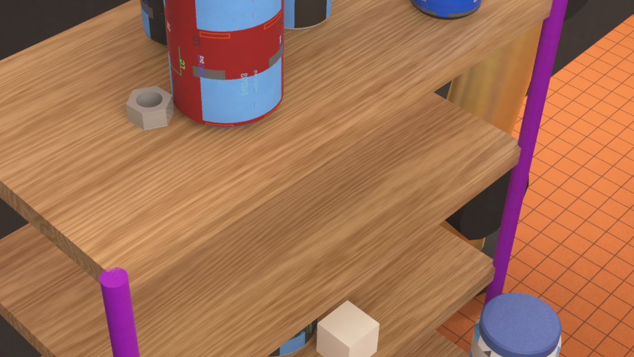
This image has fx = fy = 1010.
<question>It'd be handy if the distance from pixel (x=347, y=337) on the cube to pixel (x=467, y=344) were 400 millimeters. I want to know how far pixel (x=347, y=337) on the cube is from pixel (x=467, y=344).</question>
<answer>297 millimeters</answer>
